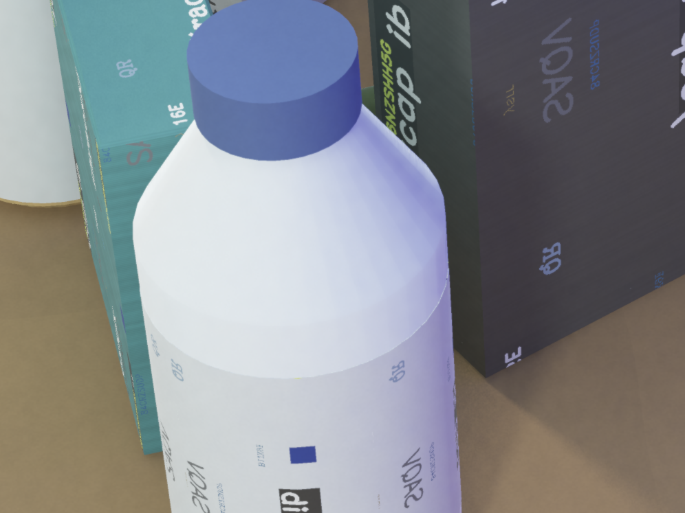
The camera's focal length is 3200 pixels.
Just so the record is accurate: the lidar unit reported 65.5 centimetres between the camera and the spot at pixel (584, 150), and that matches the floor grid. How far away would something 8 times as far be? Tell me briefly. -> That comes to 524 centimetres.
